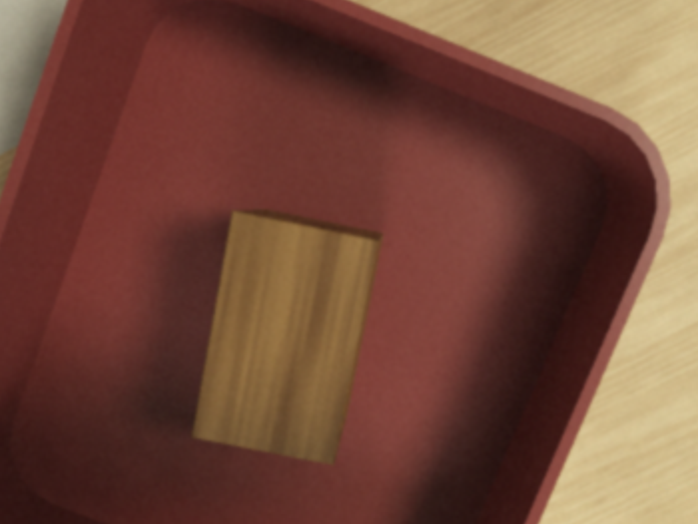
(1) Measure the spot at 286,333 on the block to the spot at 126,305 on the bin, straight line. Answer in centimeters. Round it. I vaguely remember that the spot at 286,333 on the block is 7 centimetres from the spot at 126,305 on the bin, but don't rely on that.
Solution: 8 centimetres
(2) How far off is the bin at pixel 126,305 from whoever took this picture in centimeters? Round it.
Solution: 28 centimetres
